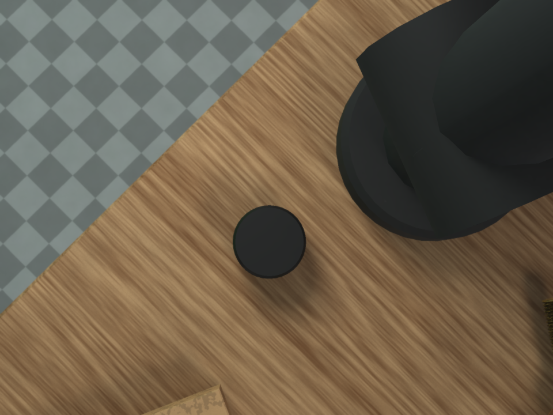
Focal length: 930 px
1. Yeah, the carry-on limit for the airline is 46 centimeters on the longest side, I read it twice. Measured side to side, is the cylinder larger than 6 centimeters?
no
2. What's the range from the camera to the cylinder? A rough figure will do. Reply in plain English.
I'd estimate 51 centimeters.
